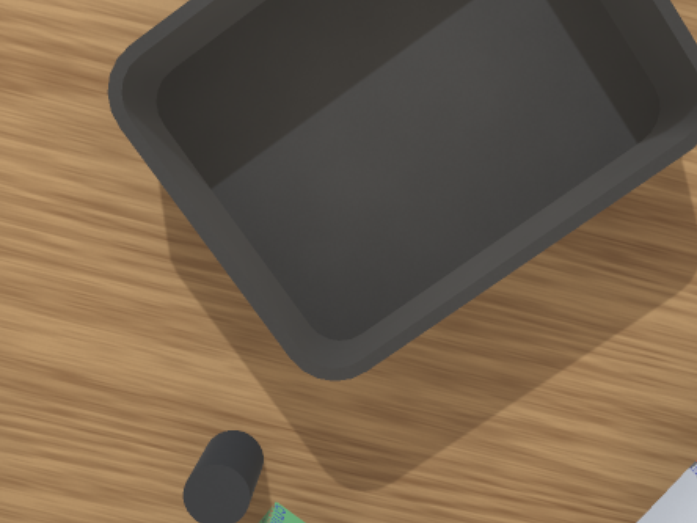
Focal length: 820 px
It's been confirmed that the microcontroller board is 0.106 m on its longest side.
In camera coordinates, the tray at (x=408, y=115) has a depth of 0.227 m.
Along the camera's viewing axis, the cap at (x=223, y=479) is 0.216 m out.
